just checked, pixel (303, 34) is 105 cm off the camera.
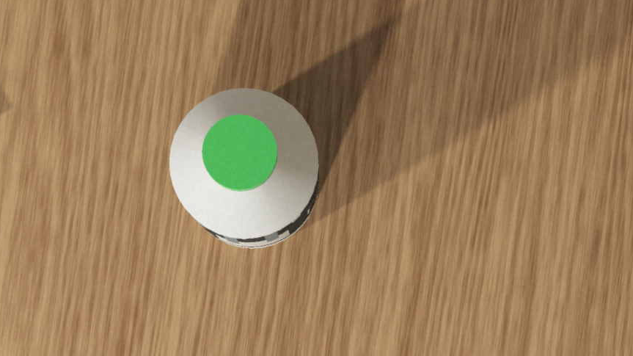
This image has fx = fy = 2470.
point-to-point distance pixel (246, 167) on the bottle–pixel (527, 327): 20.8 cm
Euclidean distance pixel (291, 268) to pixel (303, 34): 10 cm
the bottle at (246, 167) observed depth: 88.2 cm
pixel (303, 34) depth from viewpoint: 105 cm
